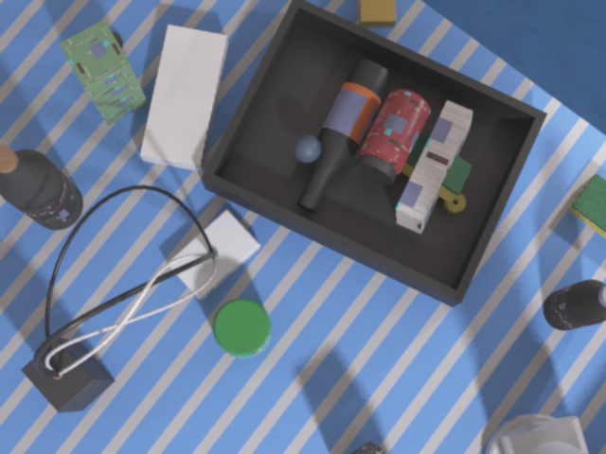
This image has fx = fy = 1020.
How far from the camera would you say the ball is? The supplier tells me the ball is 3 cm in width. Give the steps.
Real size ≈ 3.0 cm (given)
Opposite edges: (294, 148), (320, 148)
Size in the image = 320 − 294 = 26 px
Distance = focal length × real size ÷ size in the image = 1020 × 3.0 ÷ 26 = 117.7 cm
